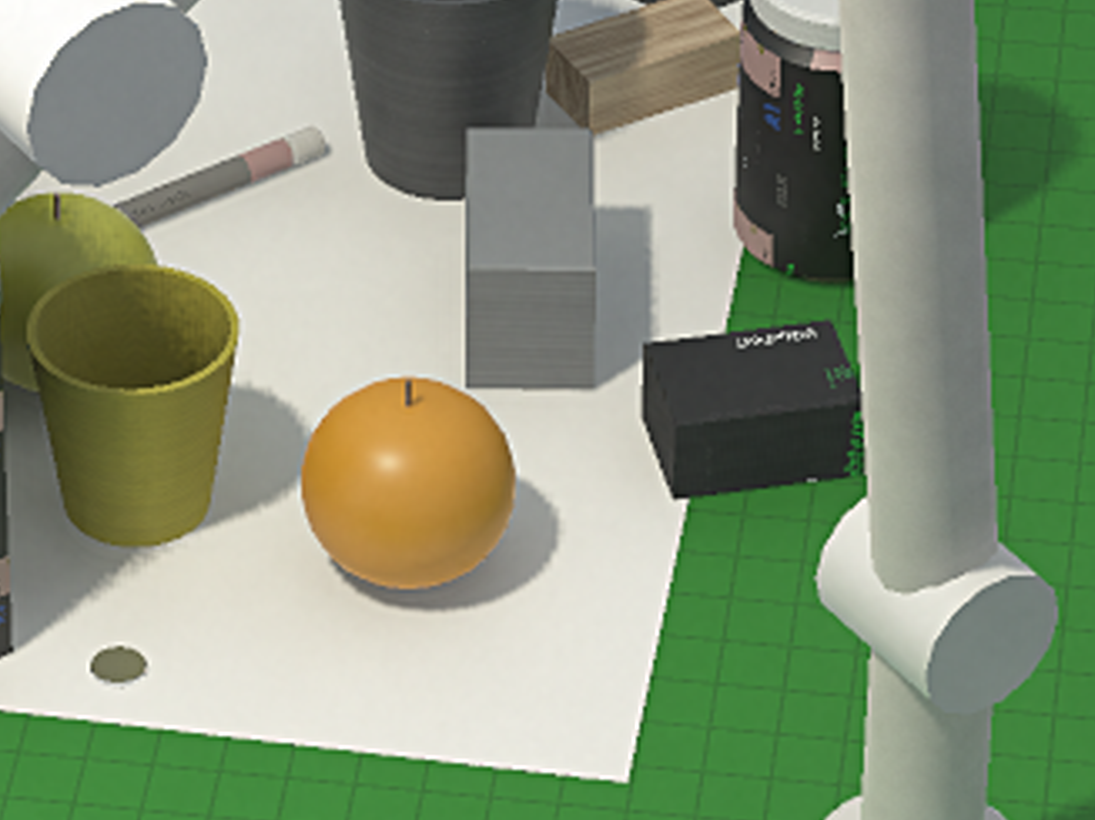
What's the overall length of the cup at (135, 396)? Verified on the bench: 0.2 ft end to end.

It's 0.2 ft long.

